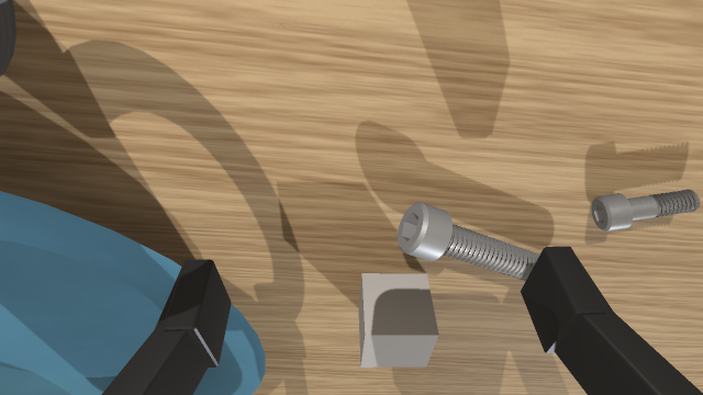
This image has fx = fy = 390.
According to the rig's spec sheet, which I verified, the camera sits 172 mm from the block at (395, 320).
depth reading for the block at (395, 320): 172 mm
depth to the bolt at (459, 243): 153 mm
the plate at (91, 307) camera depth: 197 mm
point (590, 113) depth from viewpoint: 131 mm
